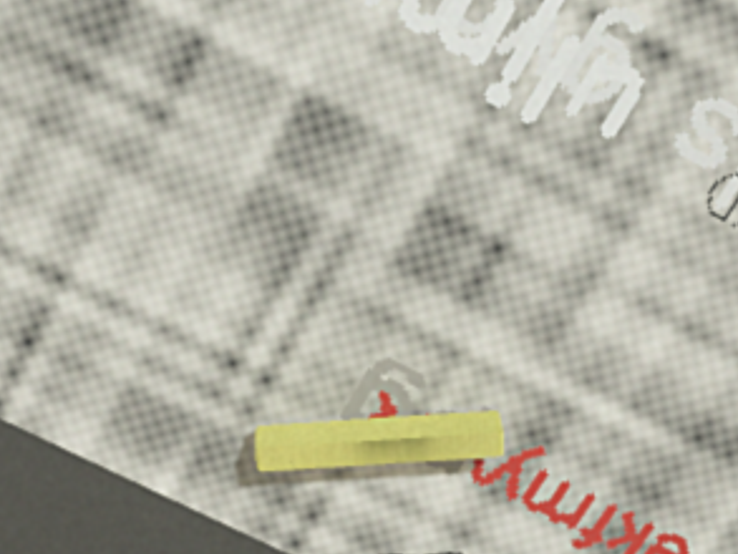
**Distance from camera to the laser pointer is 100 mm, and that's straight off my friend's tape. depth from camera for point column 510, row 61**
122 mm

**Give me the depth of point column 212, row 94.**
121 mm

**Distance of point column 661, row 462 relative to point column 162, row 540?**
71 mm

